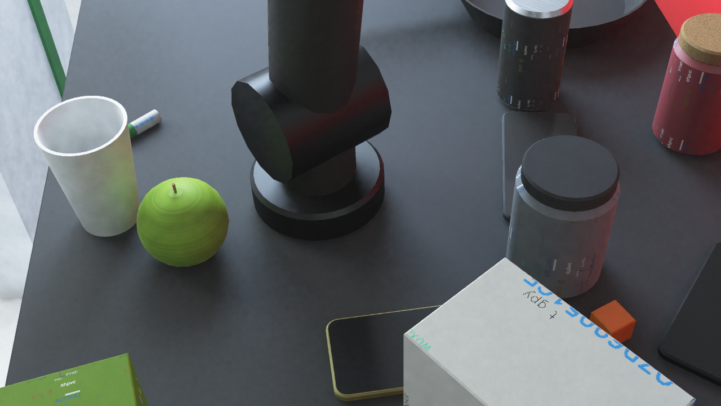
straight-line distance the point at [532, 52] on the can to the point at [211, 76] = 357 millimeters.
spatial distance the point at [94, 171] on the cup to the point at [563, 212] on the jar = 393 millimeters.
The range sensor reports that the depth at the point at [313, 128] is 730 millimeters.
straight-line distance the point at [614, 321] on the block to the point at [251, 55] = 520 millimeters.
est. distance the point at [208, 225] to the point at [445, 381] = 433 millimeters.
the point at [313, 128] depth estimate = 730 millimeters.
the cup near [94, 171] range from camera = 759 millimeters.
